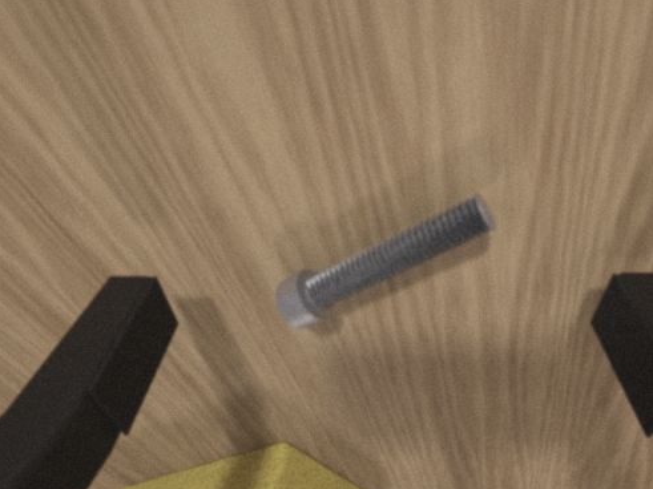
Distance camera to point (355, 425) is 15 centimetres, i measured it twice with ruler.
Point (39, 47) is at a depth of 7.8 centimetres.
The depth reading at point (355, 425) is 15 centimetres.
